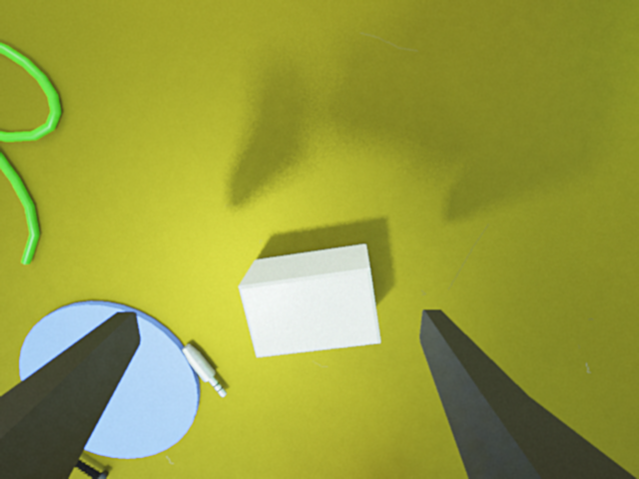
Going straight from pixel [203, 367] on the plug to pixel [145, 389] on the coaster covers 40 mm.
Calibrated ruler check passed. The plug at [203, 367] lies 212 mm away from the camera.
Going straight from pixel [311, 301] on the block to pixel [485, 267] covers 89 mm.
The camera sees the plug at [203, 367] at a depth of 212 mm.
